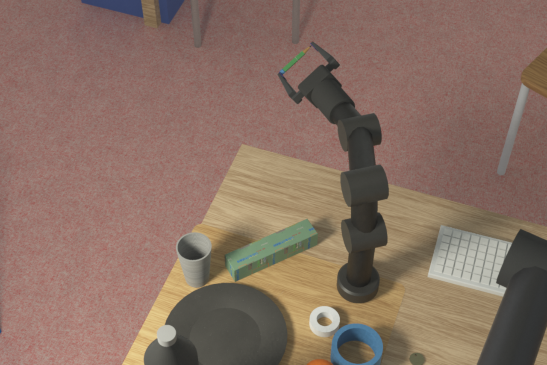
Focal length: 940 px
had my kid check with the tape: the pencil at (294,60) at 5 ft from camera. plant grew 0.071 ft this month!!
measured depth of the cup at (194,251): 5 ft
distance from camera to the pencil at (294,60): 5 ft
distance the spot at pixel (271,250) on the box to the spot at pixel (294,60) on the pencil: 1 ft
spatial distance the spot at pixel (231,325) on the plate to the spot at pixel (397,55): 5 ft
